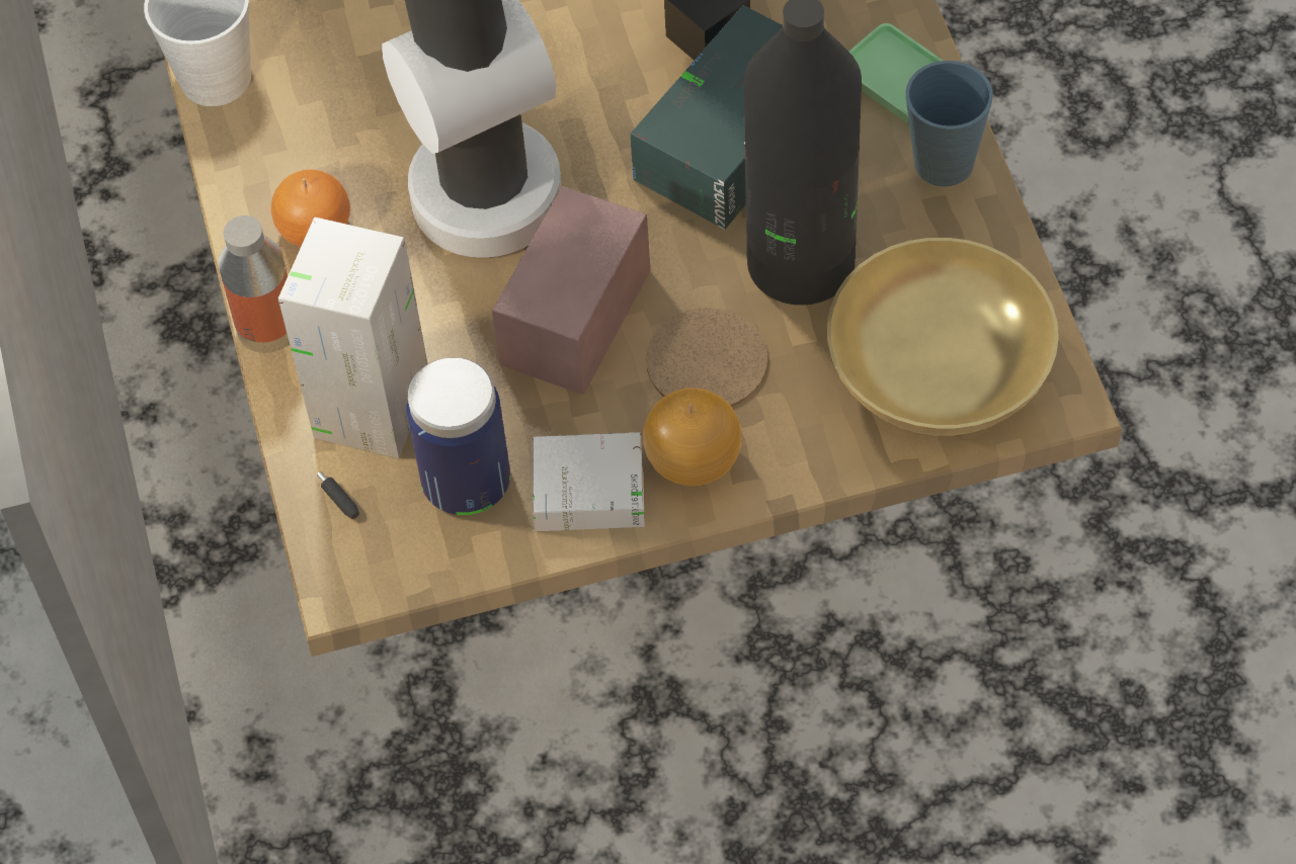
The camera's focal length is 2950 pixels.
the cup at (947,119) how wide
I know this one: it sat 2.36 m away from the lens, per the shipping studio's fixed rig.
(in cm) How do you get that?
Depth ≈ 236.0 cm, as given
Endpoints: (909, 123), (985, 123)
Size in the image = 985 - 909 = 76 px
Physical size = depth * size in the image / focal length = 236.0 * 76 / 2950 = 6.1 cm
